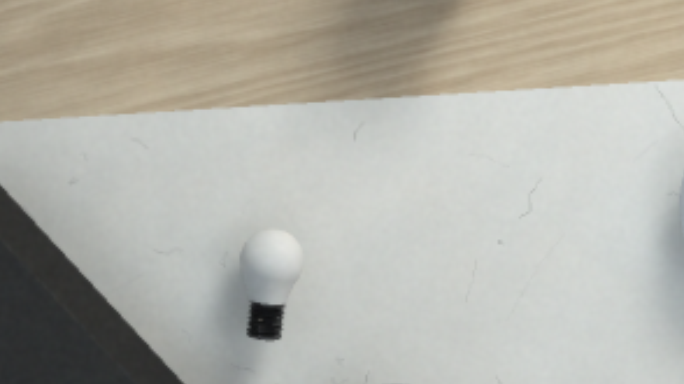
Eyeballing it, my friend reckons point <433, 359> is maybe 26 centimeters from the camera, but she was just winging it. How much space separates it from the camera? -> 29.6 centimeters
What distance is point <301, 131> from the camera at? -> 28.7 centimeters
